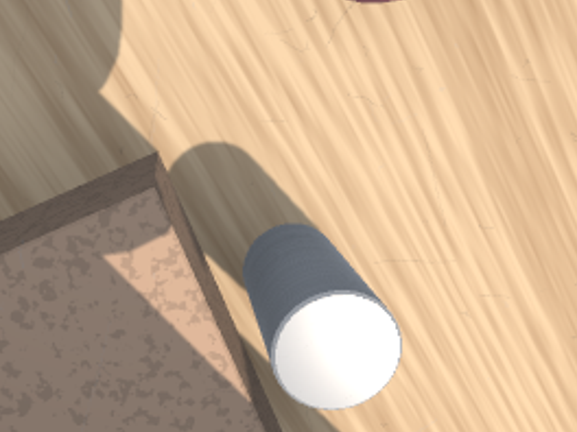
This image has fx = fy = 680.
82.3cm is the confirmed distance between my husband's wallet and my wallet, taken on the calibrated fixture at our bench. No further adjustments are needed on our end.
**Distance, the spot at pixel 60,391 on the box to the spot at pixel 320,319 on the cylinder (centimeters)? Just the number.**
6.9

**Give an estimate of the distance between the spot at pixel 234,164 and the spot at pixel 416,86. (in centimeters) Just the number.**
6.1

